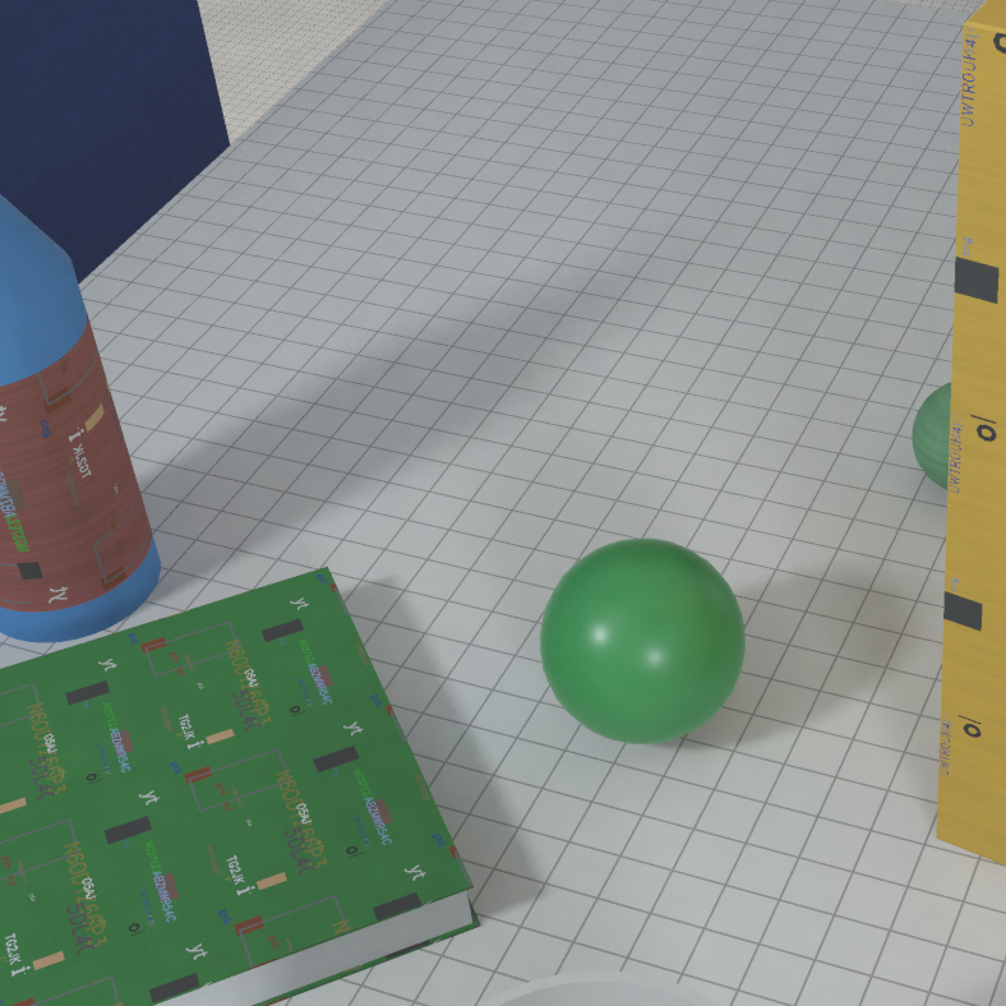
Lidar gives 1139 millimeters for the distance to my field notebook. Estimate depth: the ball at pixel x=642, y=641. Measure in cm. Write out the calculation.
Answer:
Physical size ≈ 6.5 cm
Endpoints: (540, 640), (744, 640)
Apparent size = 744 − 540 = 204 px
Focal length ≈ 2040 px
Depth = focal length × physical size / apparent size = 2040 × 6.5 / 204 = 65.0 cm
